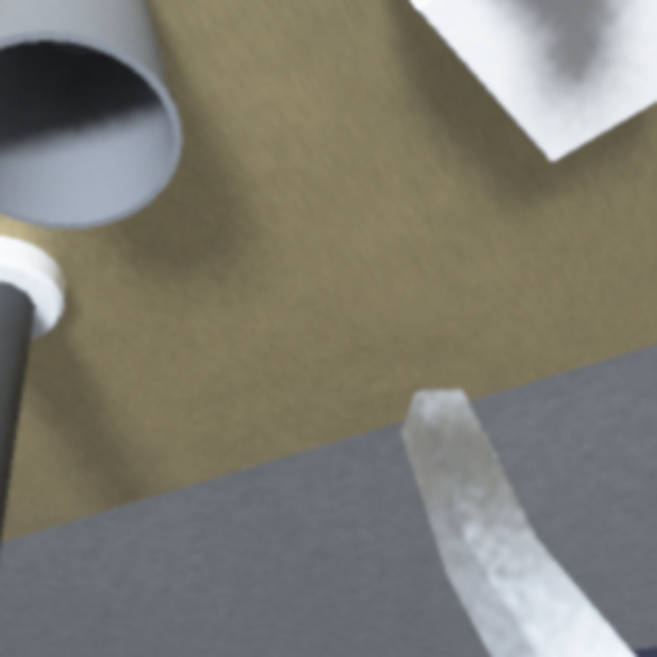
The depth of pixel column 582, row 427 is 2309 mm.
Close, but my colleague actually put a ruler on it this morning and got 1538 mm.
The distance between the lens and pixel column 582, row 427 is 1538 mm.
